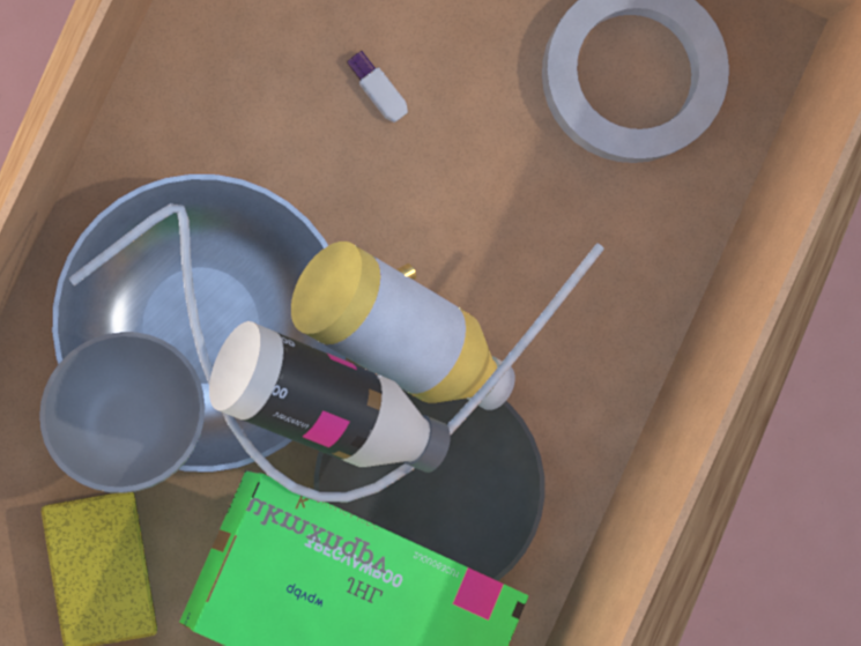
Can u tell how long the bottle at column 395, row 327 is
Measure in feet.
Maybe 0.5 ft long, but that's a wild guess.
0.4 ft.
